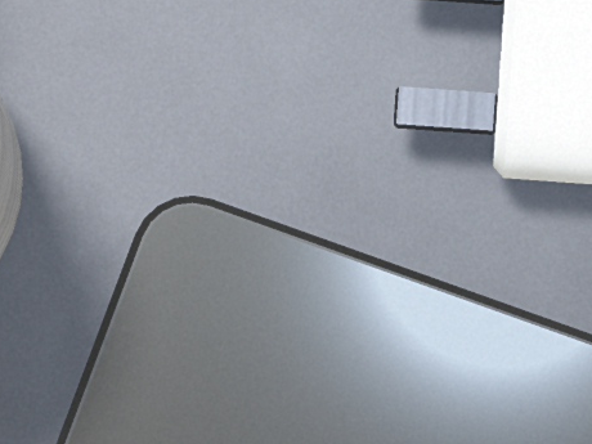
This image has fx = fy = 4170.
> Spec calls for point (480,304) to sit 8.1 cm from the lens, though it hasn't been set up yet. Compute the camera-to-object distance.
Point (480,304) is at a depth of 68.5 cm.
